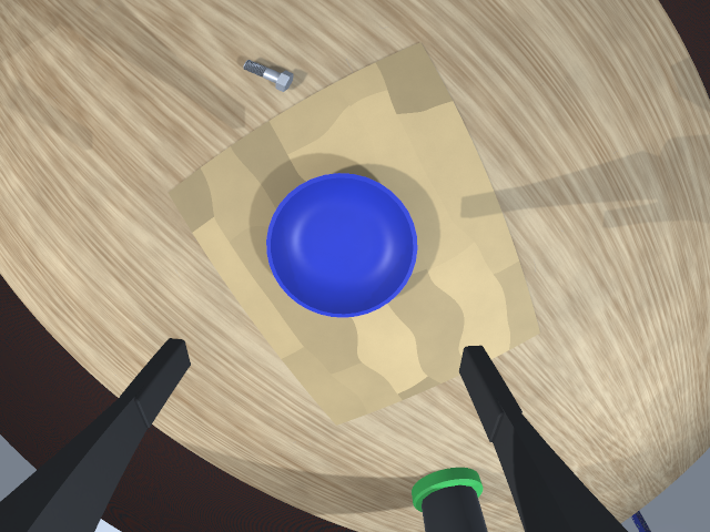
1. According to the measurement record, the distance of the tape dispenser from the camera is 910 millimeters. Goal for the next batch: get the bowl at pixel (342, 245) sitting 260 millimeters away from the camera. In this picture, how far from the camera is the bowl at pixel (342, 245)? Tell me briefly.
Maybe 237 millimeters.
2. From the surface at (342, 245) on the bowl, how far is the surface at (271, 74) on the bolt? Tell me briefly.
129 millimeters
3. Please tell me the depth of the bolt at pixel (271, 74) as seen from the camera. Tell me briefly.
Estimated at 190 millimeters.
